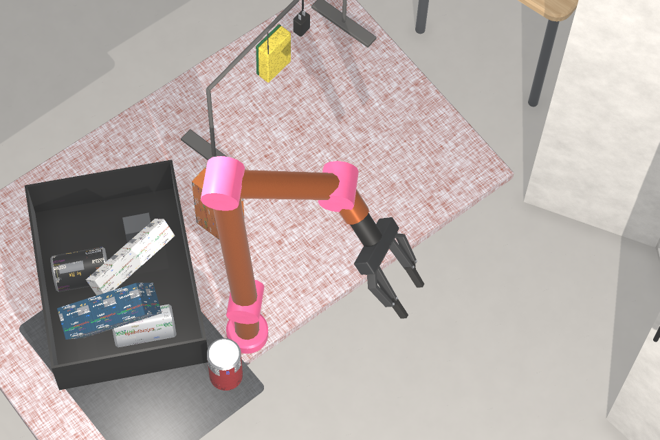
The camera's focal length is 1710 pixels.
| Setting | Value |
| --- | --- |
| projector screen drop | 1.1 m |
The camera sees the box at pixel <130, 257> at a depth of 3.4 m.
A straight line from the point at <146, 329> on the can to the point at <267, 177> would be 0.6 m long.
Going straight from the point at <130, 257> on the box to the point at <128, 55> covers 1.4 m.
